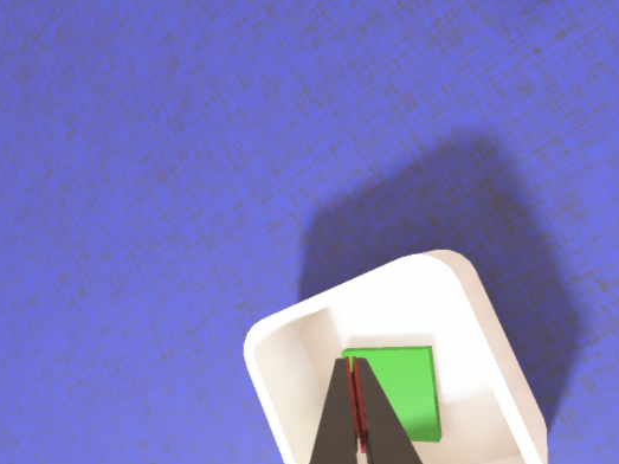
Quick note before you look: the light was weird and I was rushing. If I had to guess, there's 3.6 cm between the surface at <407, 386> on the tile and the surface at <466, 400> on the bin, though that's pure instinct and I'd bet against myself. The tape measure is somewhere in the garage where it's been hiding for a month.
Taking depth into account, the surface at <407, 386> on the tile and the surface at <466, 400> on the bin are 2.9 cm apart.
